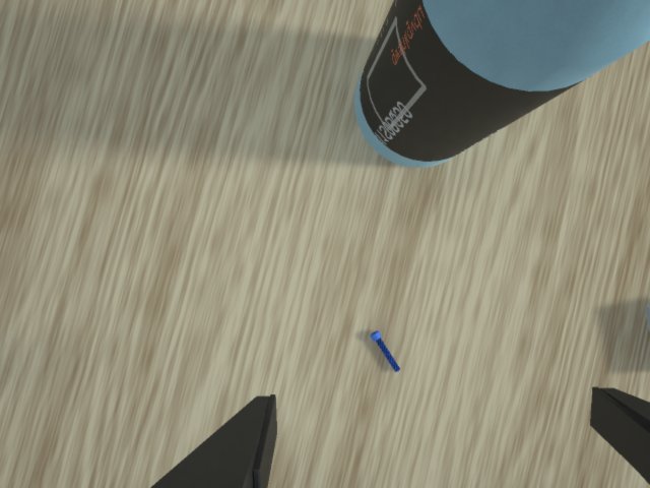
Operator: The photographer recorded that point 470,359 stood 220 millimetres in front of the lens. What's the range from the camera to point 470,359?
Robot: That's 220 millimetres.
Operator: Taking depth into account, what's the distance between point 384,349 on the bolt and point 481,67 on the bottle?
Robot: 132 millimetres
